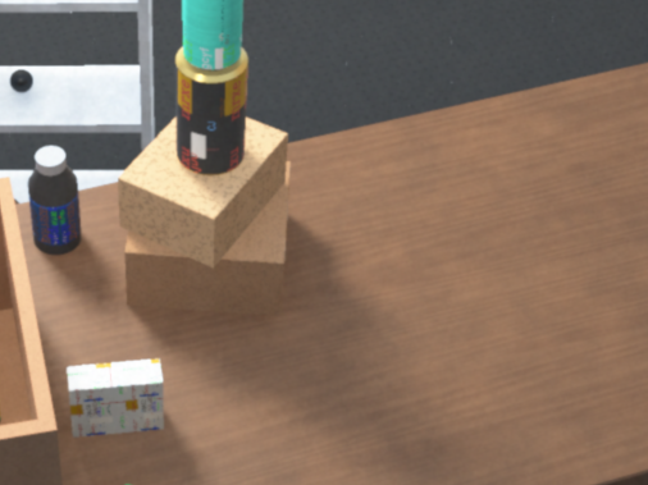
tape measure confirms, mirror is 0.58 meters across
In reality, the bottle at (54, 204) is 0.05 meters wide.
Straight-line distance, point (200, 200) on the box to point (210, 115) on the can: 0.08 meters.
